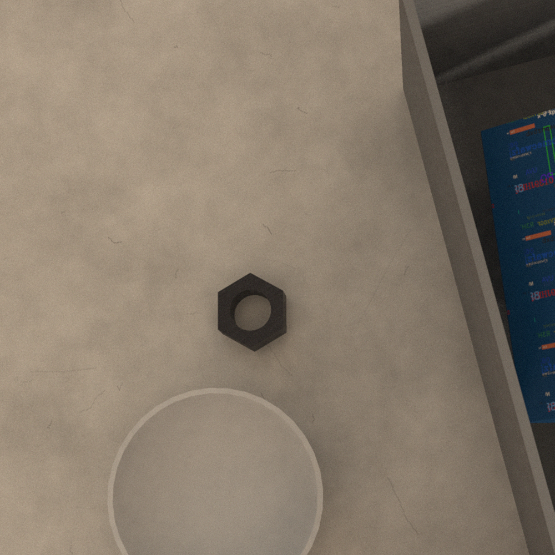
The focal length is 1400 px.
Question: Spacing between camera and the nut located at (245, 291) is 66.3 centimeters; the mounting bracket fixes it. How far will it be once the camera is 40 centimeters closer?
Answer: 26.3 centimeters

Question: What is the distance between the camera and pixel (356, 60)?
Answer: approx. 69.3 centimeters

